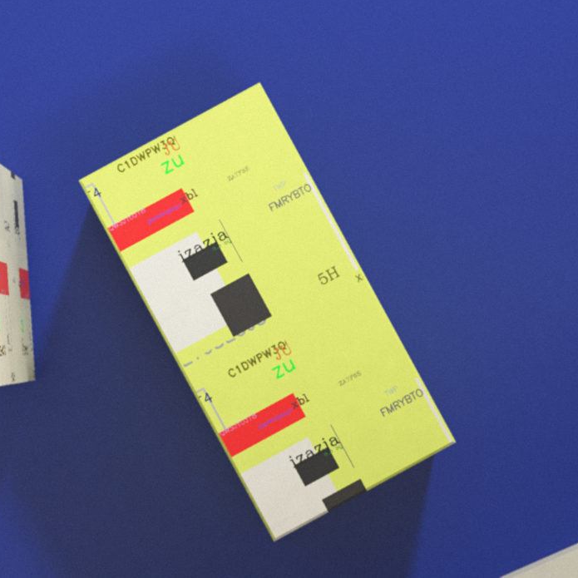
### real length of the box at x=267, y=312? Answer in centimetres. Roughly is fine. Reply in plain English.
Around 12 cm, longest side.

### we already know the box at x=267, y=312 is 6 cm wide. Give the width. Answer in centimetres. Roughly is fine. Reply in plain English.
6 cm

